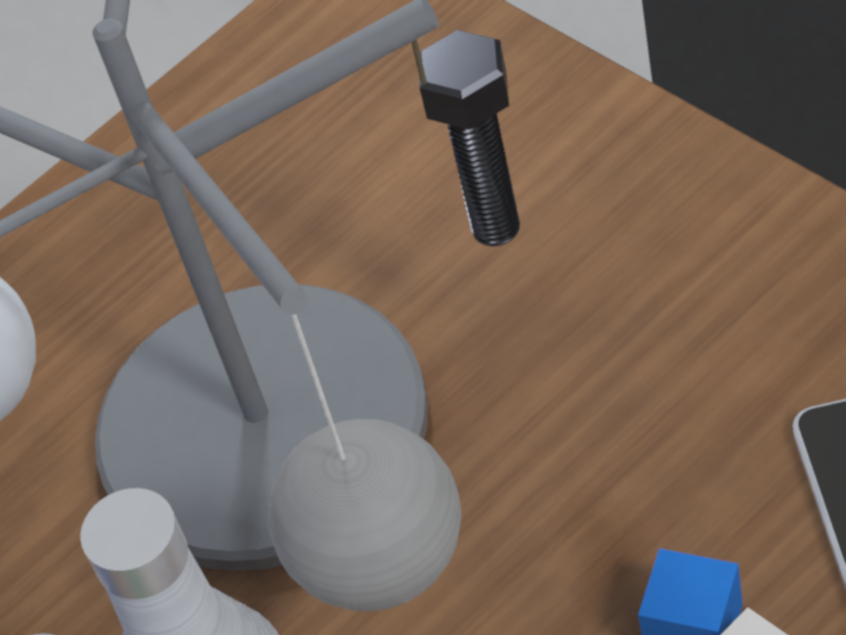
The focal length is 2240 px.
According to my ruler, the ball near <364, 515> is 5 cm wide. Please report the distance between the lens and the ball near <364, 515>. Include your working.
Real size = 5.0 cm (from the question)
Opposite edges: (269, 515), (460, 515)
Apparent size = 460 - 269 = 191 px
Distance = focal length · real size / apparent size = 2240 · 5.0 / 191 = 58.6 cm
